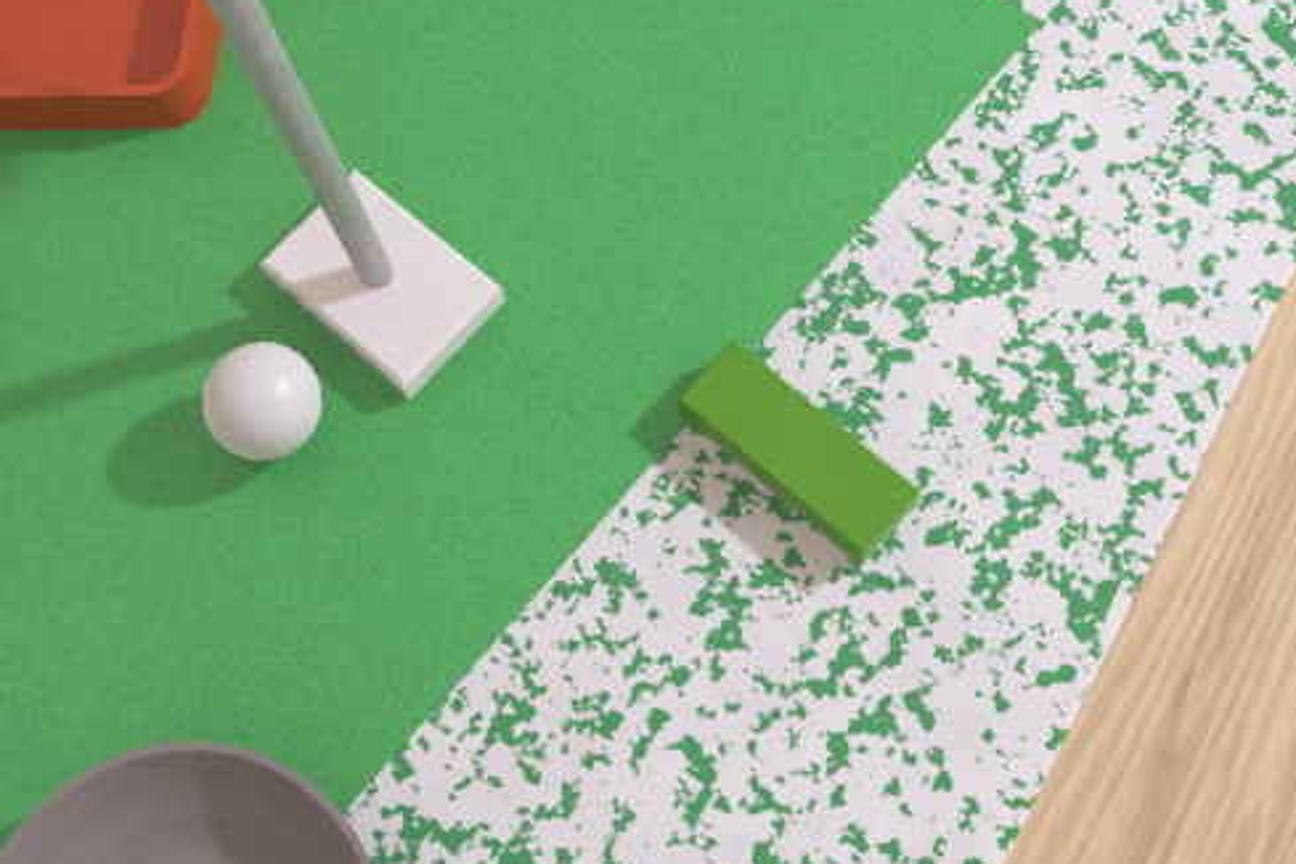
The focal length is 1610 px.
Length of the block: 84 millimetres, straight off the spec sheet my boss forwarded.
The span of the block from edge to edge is 33 millimetres.
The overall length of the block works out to 84 millimetres.
